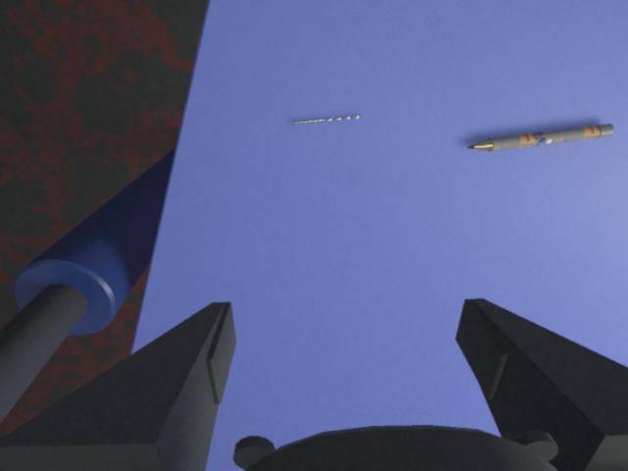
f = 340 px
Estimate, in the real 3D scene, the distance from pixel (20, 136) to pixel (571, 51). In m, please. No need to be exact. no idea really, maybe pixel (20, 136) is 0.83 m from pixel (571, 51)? 1.14 m
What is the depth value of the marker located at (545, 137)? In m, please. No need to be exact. 0.3 m
